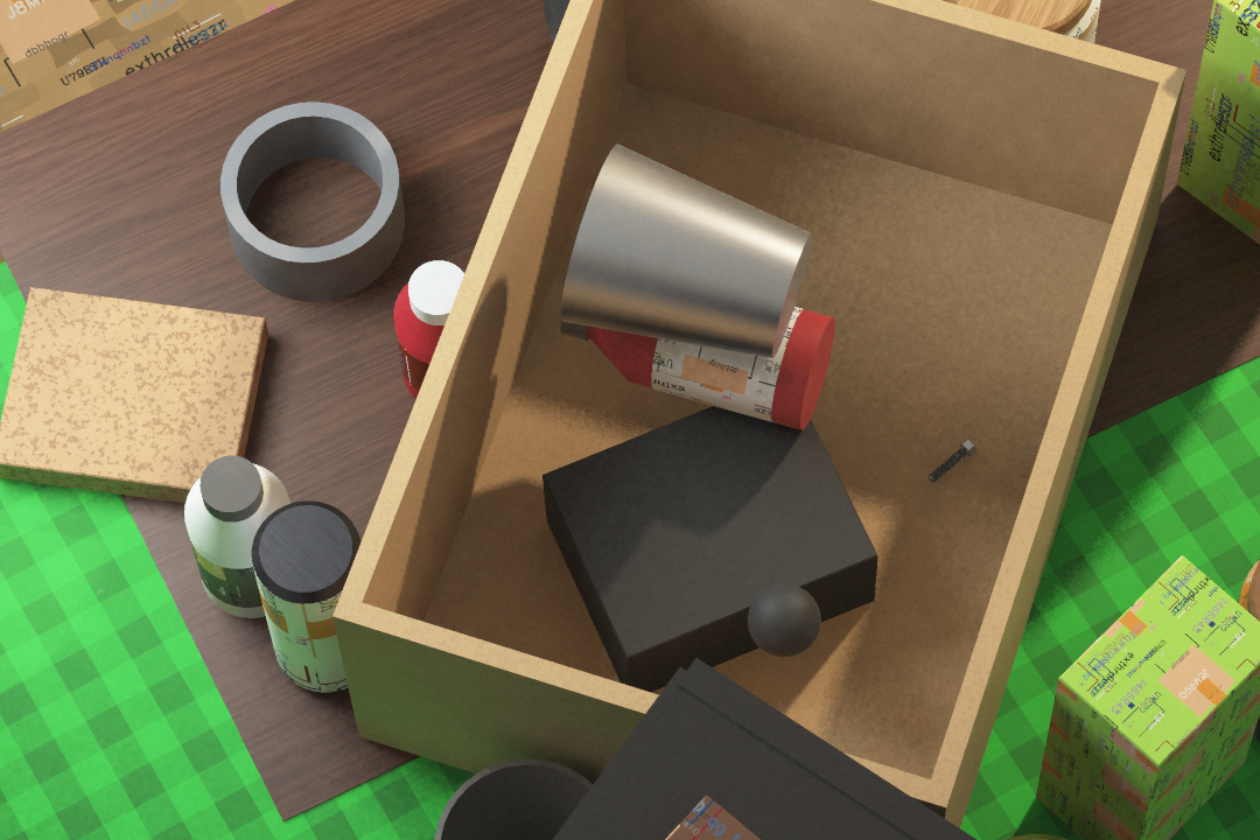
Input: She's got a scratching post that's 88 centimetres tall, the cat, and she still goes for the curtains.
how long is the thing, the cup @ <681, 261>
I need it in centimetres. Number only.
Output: 11
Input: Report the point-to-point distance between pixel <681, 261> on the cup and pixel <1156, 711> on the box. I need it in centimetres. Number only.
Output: 31
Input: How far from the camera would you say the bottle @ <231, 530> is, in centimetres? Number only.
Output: 226
